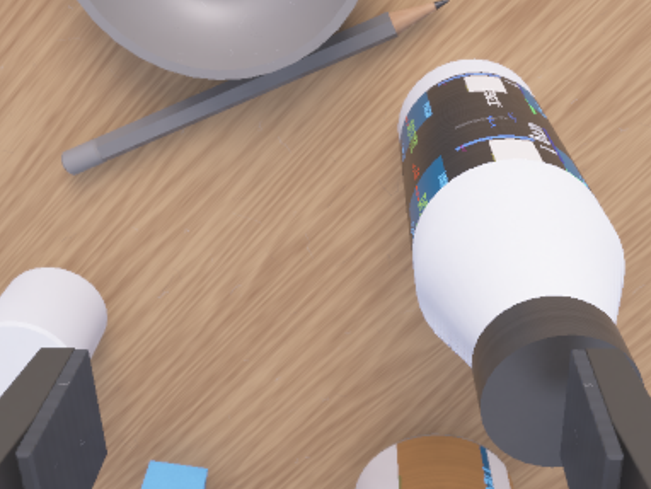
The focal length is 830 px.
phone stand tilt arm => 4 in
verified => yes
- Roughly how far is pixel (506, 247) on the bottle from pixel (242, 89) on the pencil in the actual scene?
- 5 in
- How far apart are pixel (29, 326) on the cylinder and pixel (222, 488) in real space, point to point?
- 4.8 in
